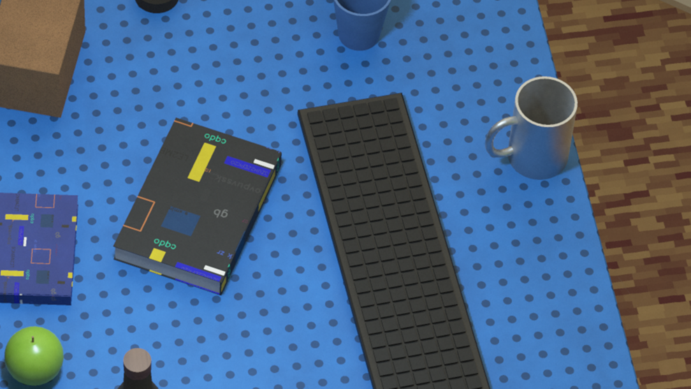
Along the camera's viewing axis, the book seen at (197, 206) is 12.8 feet out.
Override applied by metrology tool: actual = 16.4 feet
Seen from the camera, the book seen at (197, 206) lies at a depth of 16.4 feet.
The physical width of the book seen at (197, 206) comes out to 0.6 feet.
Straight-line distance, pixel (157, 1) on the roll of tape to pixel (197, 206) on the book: 1.3 feet.
